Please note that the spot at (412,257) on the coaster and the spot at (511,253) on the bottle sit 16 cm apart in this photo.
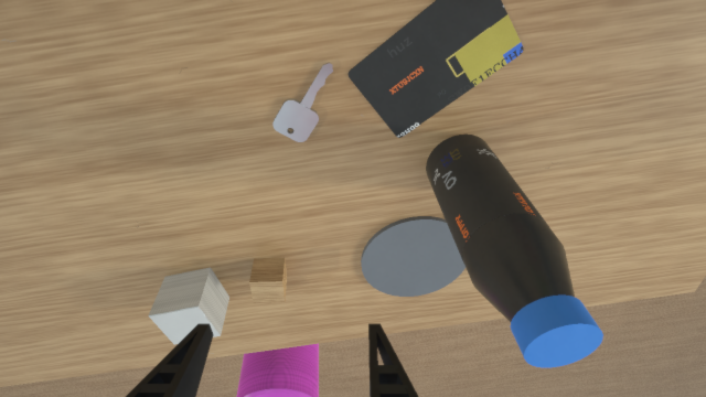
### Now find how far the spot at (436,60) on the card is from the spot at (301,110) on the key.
A string stretched from the spot at (301,110) on the key to the spot at (436,60) on the card would measure 9.3 cm.

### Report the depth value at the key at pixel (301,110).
In camera coordinates, the key at pixel (301,110) has a depth of 24.9 cm.

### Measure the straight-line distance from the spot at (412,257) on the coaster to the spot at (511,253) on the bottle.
From the spot at (412,257) on the coaster to the spot at (511,253) on the bottle it is 16 cm.

